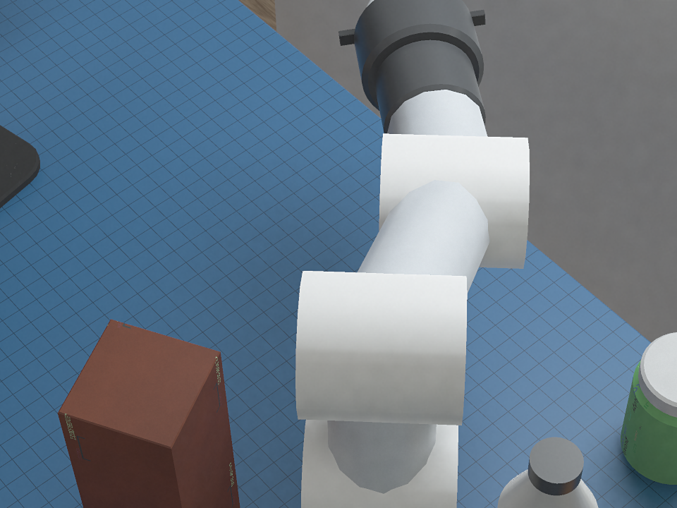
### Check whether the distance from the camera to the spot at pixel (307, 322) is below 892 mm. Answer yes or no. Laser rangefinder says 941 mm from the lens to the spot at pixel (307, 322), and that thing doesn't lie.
No.

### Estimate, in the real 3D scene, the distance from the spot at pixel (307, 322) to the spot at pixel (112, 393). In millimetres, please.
~164 mm.

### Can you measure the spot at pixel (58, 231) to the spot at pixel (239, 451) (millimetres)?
~276 mm.

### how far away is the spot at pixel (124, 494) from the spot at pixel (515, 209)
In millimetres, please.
~319 mm.

